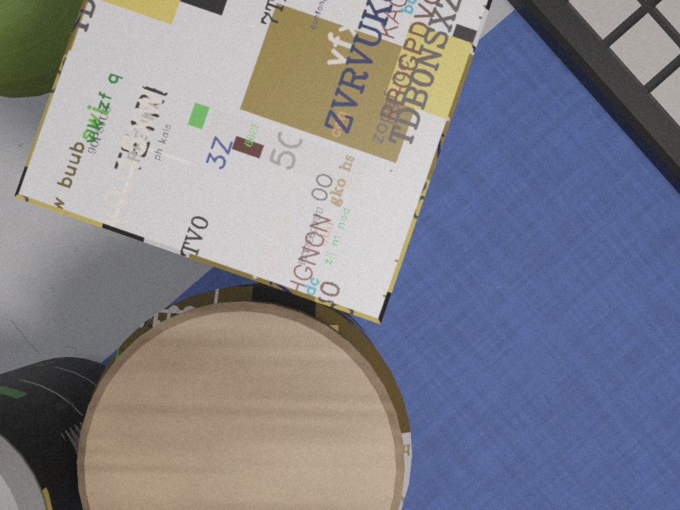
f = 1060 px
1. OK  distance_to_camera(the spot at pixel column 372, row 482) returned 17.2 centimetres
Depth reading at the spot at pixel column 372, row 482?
17.2 centimetres
